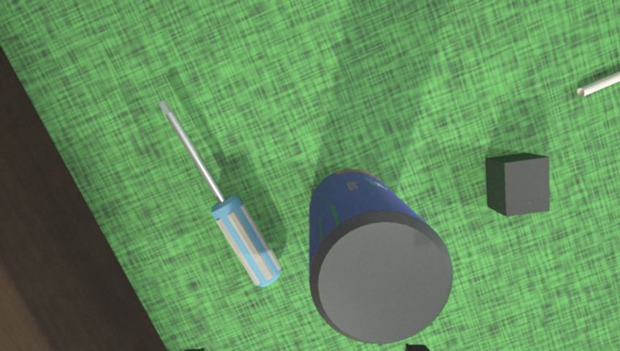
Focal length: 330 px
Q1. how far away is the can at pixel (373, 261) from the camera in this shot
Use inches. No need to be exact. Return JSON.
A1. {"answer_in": 6}

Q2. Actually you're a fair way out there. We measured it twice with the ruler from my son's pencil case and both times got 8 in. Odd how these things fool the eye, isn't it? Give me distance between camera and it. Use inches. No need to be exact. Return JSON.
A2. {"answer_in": 8}

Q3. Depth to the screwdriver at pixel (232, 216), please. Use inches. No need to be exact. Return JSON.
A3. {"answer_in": 13}

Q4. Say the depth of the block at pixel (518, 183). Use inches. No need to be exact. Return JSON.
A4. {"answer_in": 13}

